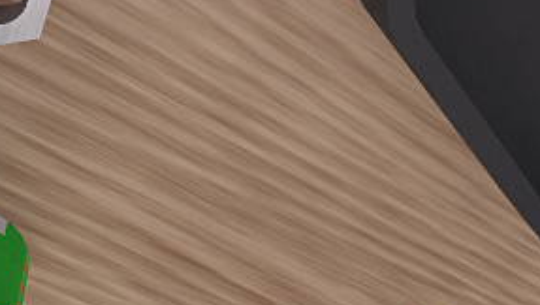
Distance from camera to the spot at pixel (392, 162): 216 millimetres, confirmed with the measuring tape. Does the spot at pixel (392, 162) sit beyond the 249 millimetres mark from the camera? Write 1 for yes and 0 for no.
0

